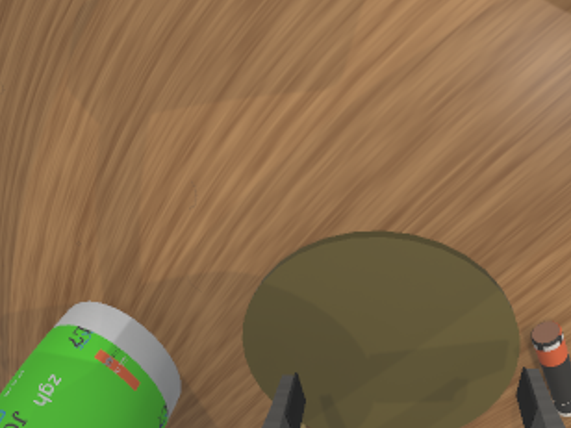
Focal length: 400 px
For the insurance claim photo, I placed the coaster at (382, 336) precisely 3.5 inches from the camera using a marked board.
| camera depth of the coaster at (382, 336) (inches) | 3.5 |
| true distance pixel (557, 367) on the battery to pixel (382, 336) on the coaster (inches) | 1.8 |
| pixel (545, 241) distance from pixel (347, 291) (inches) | 1.8 |
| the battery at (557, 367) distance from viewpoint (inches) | 2.9 |
